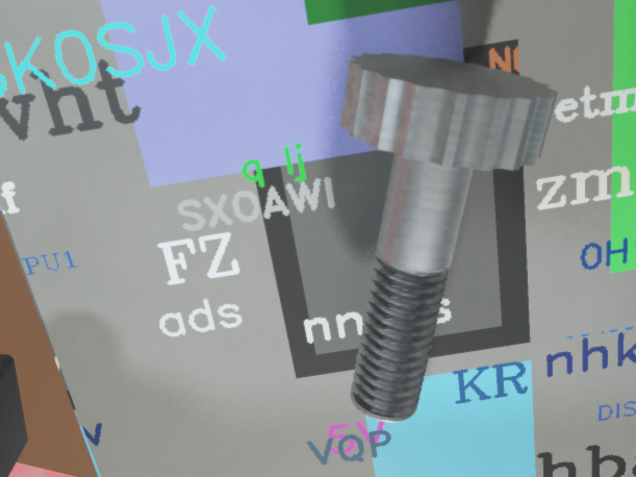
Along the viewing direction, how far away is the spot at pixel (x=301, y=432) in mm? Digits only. 136
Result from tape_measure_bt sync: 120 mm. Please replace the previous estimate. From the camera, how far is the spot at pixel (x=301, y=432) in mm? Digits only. 120
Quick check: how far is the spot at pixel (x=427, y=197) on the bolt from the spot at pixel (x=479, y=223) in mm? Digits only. 24
